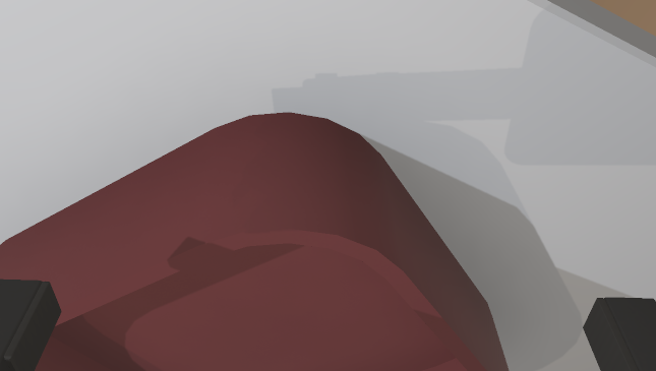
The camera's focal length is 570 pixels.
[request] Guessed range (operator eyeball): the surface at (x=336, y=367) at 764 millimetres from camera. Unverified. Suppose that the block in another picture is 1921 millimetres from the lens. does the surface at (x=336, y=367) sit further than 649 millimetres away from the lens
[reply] No.
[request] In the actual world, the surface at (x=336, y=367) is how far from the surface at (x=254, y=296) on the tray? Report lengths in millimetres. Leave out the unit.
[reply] 72
